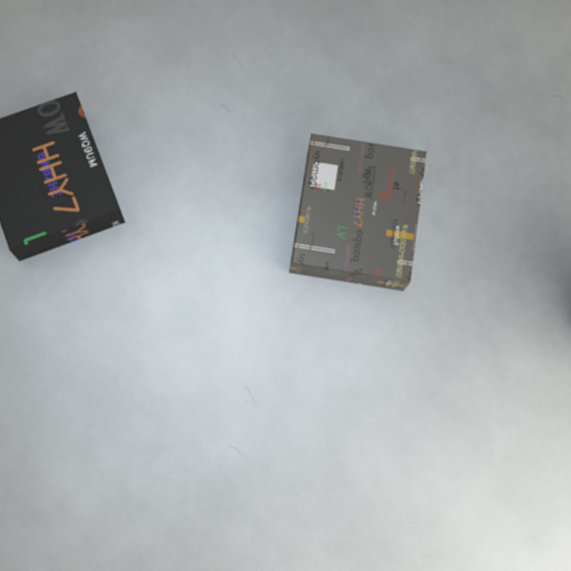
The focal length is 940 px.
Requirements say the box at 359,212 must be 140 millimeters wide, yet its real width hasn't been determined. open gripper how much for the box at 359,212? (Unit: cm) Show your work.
Distance ≈ 57.9 cm
Edges: (300, 203), (417, 221)
Size in the image = √((417 − 300)² + (221 − 203)²) = 118 px
True size = distance × size in the image ÷ focal length = 57.9 × 118 ÷ 940 = 7.3 cm
